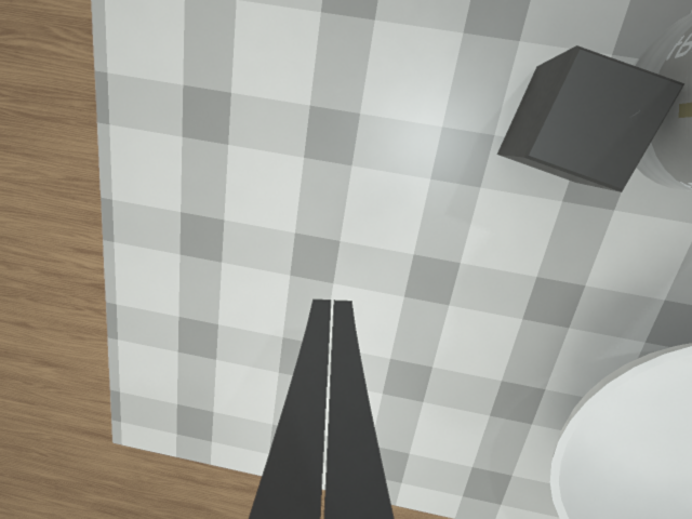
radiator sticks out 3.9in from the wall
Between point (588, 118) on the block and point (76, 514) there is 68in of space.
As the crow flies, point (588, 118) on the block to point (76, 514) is 68in.
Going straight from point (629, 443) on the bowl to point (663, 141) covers 3.7in.
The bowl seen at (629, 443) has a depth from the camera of 4.6in.
